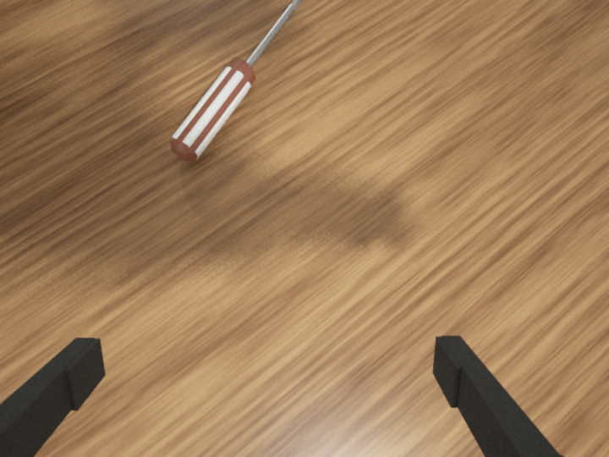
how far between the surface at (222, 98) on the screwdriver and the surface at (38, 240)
133 mm
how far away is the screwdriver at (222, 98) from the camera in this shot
232 mm
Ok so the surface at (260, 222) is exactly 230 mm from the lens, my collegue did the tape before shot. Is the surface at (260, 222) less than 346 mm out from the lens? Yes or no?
yes
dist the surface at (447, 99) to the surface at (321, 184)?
103 mm
